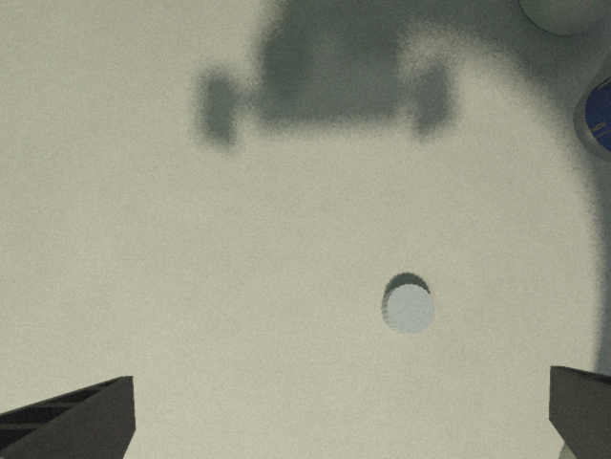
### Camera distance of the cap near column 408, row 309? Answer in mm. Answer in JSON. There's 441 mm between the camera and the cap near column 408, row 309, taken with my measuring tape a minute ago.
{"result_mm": 441}

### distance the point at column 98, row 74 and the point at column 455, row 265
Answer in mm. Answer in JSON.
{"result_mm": 351}

